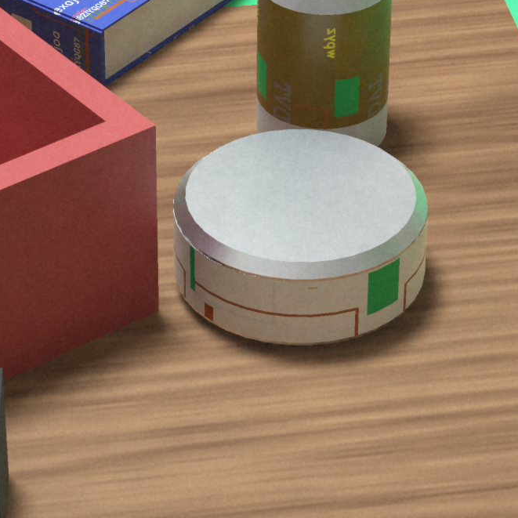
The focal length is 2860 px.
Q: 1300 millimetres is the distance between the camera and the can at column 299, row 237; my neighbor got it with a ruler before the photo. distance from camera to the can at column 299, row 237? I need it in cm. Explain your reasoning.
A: Distance from the camera = 130.0 cm (your figure)
No estimate is needed, so the answer is 130.0 cm.
